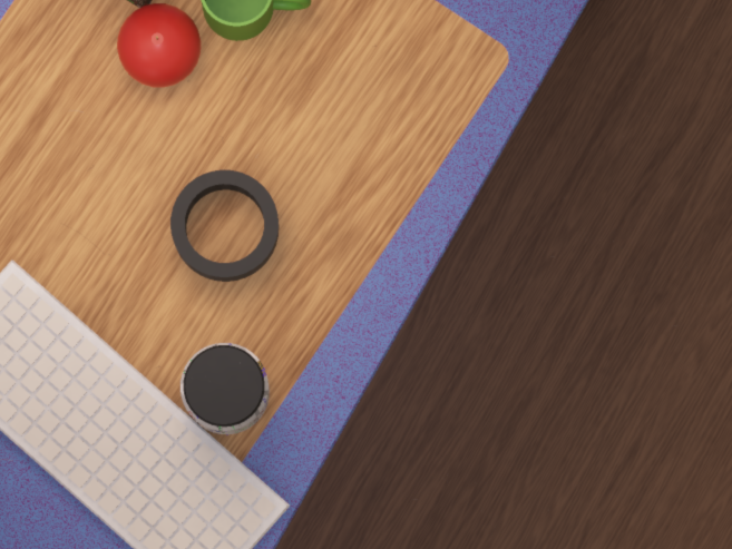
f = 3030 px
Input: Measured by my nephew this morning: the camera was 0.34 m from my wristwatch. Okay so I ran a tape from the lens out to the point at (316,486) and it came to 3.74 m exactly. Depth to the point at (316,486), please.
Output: 3.74 m
